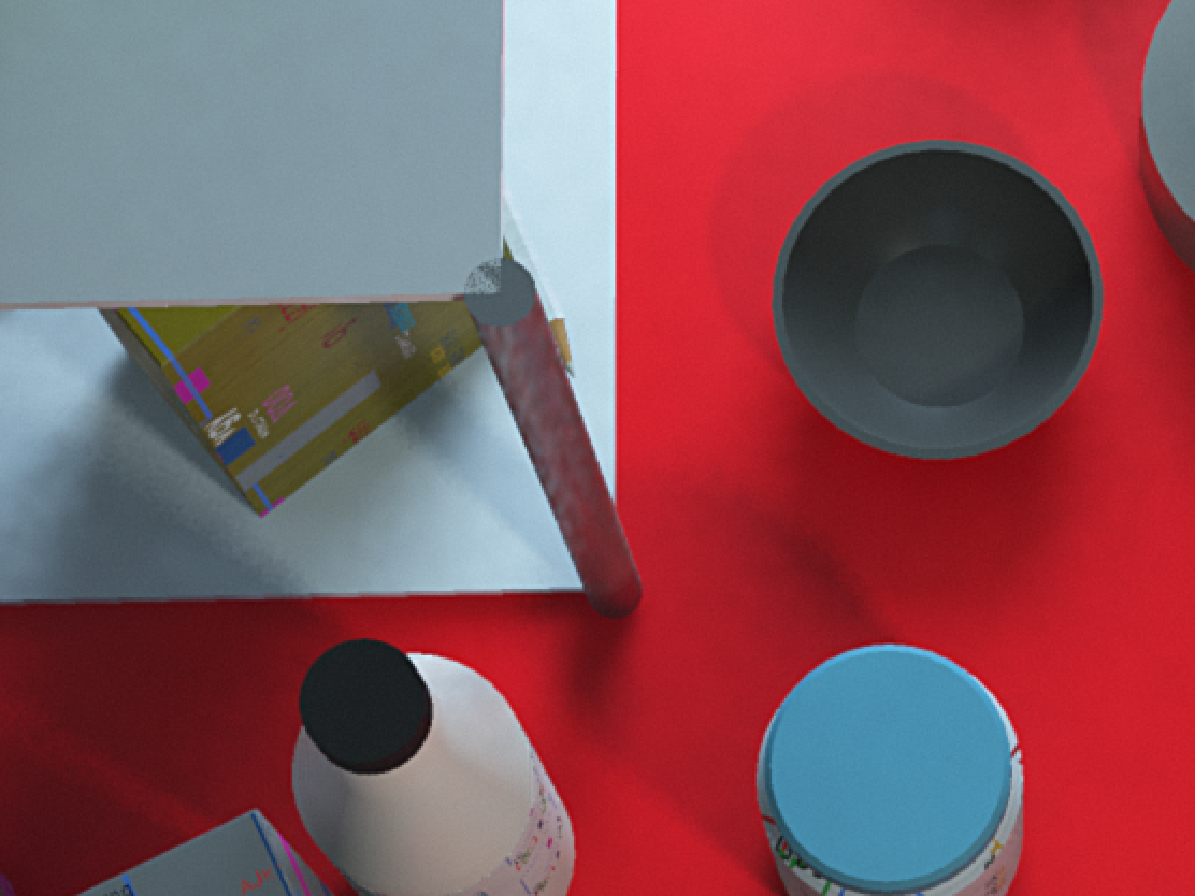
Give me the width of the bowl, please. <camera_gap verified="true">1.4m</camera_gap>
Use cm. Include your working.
Depth = 140.0 cm (from the question)
Edges: (772, 299), (1101, 299)
Size in pixels = 1101 - 772 = 329 px
Focal length ≈ 4880 px
Physical size = depth · size in pixels / focal length = 140.0 · 329 / 4880 = 9.4 cm
